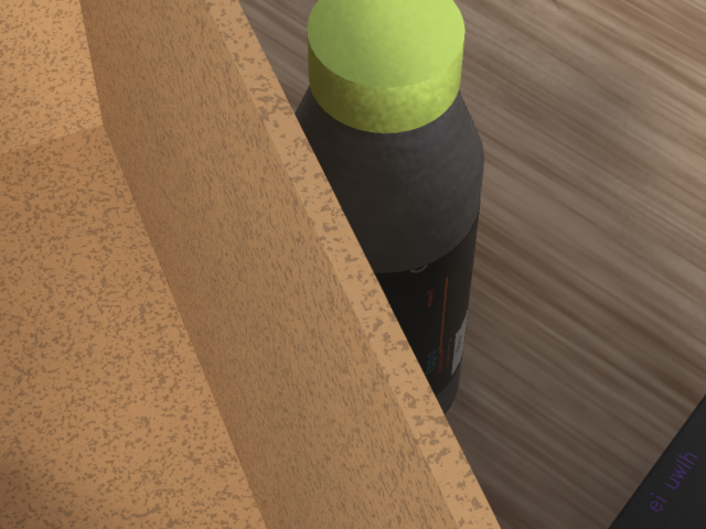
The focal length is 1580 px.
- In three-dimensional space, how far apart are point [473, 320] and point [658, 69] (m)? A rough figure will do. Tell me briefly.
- About 0.1m.
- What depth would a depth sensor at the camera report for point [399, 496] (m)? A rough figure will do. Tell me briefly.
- Its depth is about 0.22m.
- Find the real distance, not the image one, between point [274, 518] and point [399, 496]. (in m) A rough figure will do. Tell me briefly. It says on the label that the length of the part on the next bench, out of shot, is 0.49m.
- roughly 0.14m
